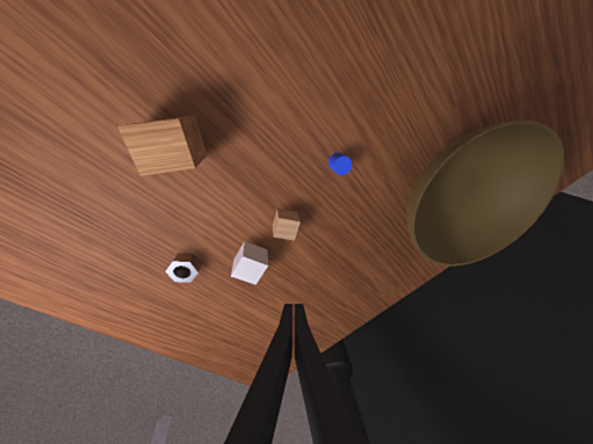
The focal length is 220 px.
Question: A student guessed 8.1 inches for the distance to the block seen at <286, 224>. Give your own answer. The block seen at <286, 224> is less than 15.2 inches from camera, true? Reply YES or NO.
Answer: YES

